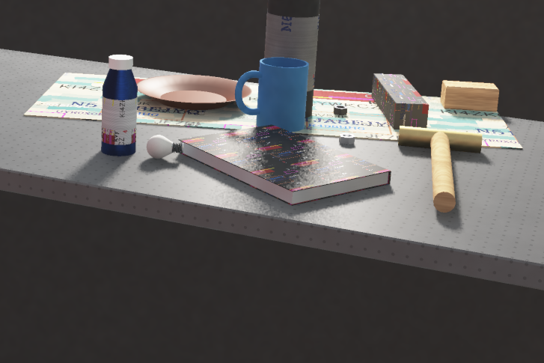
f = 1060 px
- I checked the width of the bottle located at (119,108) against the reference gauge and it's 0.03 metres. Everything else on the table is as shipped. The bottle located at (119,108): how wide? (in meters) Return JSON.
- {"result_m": 0.03}
